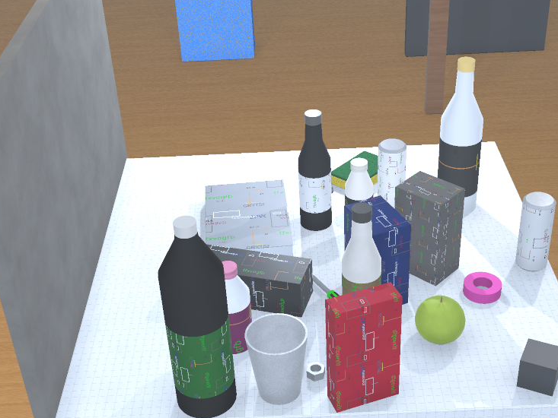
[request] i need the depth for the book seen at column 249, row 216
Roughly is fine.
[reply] I'd estimate 64 inches.
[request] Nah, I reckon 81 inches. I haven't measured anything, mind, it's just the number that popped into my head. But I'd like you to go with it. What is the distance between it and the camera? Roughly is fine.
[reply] It's 64 inches away.
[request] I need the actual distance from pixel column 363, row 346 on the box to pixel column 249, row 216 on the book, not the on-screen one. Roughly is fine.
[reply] The distance is about 19 inches.
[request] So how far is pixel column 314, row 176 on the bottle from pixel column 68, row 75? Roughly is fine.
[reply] They're about 18 inches apart.
